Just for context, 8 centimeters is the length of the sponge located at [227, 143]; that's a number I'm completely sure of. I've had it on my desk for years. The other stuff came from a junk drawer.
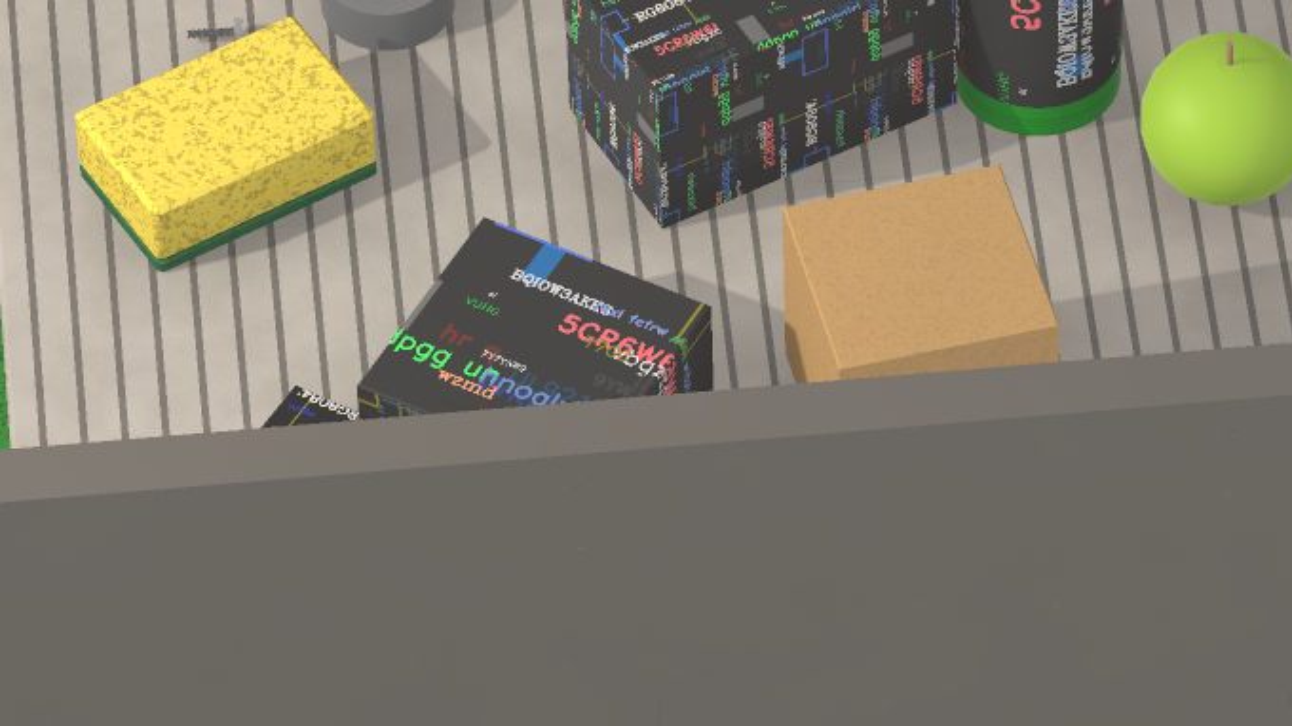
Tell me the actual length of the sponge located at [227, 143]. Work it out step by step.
Real size = 8.0 cm, as given
Answer: 8.0 cm
